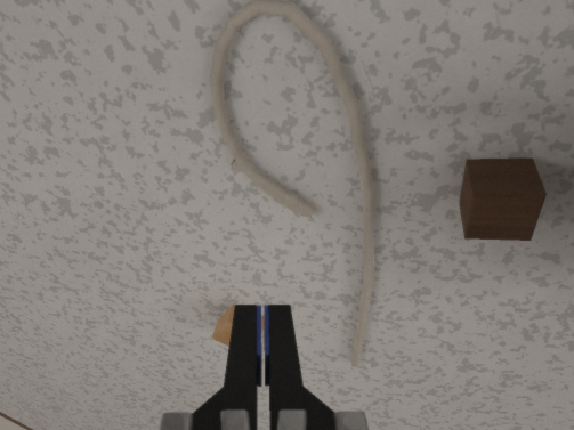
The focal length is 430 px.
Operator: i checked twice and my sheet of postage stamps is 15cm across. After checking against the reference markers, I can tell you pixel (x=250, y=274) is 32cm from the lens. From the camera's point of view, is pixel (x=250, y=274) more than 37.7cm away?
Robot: no
